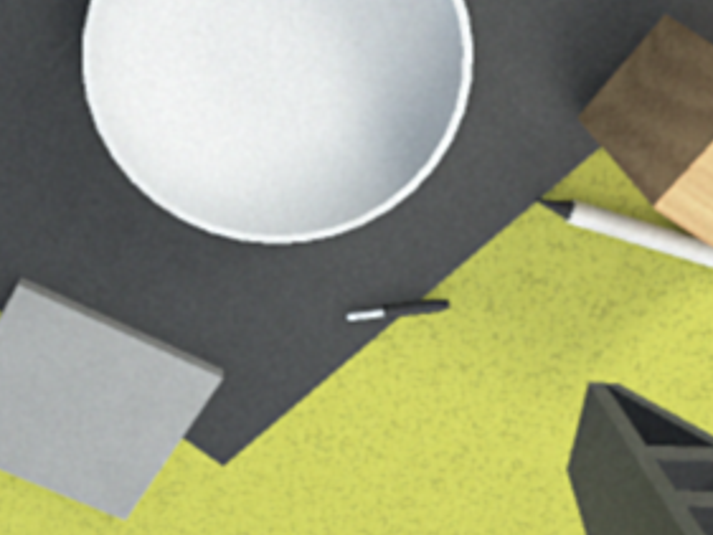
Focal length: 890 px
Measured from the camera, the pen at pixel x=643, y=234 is 17 in away.
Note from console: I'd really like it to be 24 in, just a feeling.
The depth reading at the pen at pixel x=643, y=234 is 17 in.
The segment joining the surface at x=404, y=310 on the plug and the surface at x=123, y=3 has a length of 8 in.
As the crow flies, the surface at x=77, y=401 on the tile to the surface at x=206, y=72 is 7 in.
